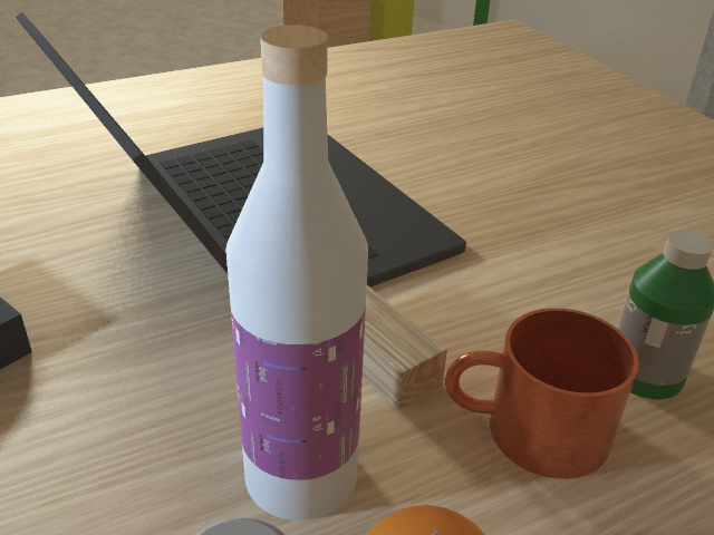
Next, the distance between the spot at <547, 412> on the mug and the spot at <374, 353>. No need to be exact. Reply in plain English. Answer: Taking depth into account, the spot at <547, 412> on the mug and the spot at <374, 353> are 14 centimeters apart.
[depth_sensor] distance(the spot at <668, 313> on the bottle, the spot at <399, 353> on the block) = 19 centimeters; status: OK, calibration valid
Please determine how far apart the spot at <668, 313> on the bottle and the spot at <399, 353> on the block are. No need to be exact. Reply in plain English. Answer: Taking depth into account, the spot at <668, 313> on the bottle and the spot at <399, 353> on the block are 19 centimeters apart.
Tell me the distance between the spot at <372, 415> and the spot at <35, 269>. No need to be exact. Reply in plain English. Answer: The 3D distance between the spot at <372, 415> and the spot at <35, 269> comes to 34 centimeters.
